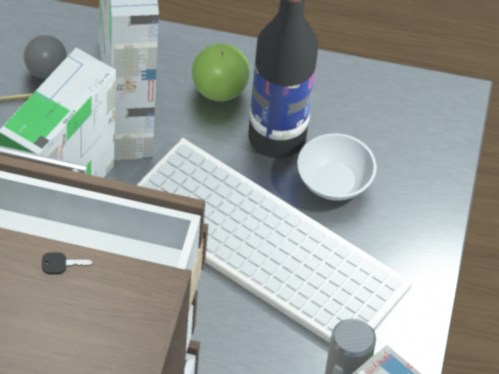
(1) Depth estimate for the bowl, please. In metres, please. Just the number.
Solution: 3.07
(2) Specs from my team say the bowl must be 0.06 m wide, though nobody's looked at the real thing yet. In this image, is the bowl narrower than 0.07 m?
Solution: No.
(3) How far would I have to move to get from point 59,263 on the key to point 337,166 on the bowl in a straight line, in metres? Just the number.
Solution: 0.7
